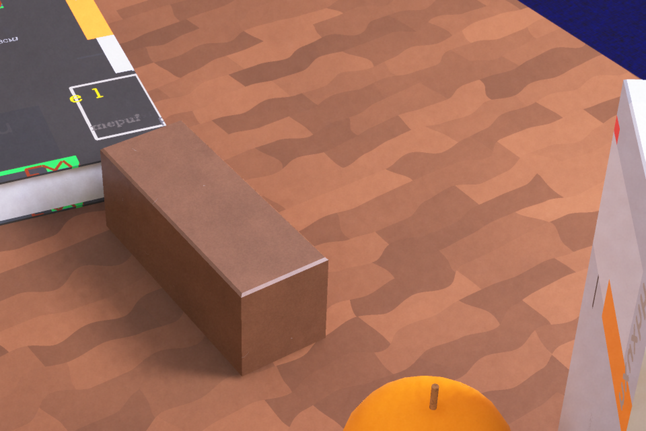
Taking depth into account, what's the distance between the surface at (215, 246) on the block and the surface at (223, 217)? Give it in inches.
Roughly 0.7 inches
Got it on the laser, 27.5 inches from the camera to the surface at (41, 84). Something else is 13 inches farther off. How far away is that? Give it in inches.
40.5 inches
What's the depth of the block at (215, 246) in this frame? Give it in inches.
Roughly 22.7 inches
